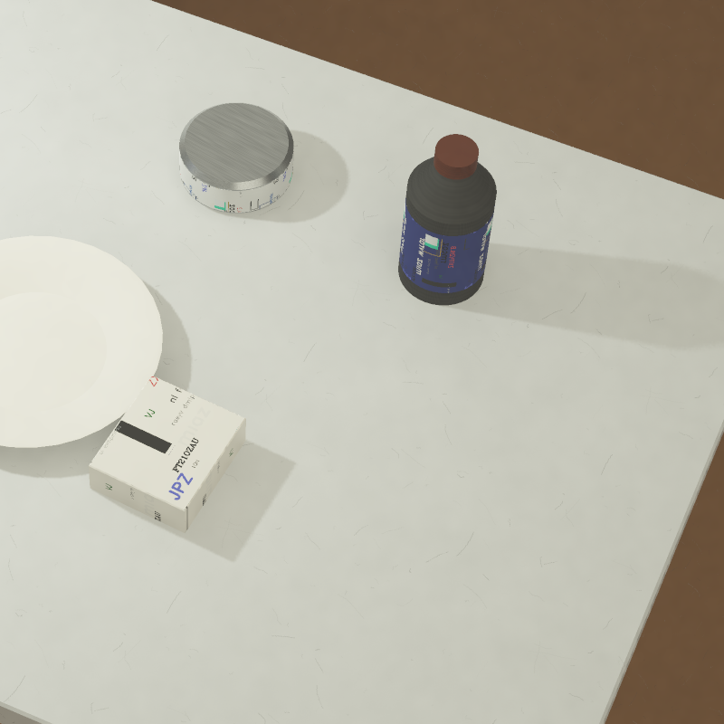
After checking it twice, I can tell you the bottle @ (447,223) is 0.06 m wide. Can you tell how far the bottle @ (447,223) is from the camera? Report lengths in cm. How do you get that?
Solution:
Physical span = 6.0 cm, as given
Endpoints: (404, 213), (491, 225)
Span in pixels = sqrt((491 - 404)^2 + (225 - 213)^2) = 88 px
Focal length ≈ 2370 px
Depth = focal length * physical span / span in pixels = 2370 * 6.0 / 88 = 161.6 cm
